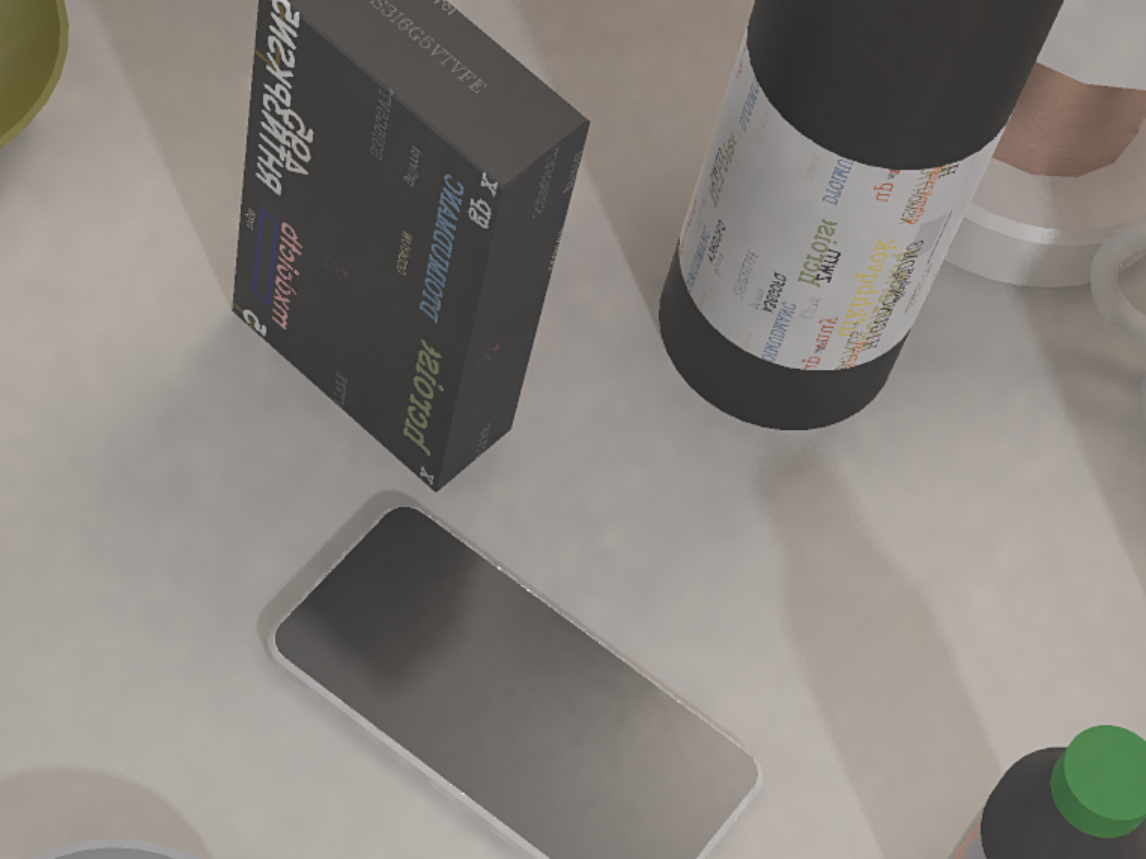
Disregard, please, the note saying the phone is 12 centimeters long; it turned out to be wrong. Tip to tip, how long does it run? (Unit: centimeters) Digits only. 15.7
